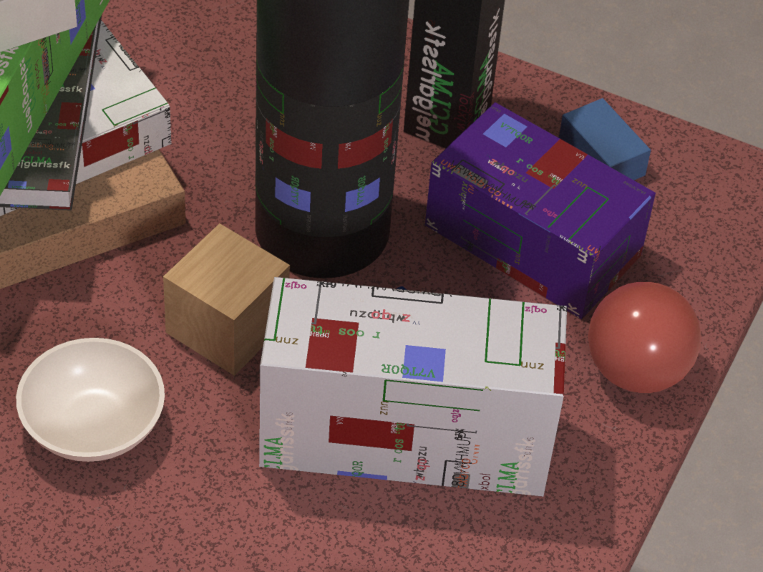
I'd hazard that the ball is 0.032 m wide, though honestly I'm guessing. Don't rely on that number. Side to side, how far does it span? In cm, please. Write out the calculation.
Depth ≈ 121.5 cm
Opposite edges: (588, 337), (701, 337)
Size in pixels = 701 - 588 = 113 px
Focal length ≈ 2040 px
True size = depth * size in pixels / focal length = 121.5 * 113 / 2040 = 6.7 cm
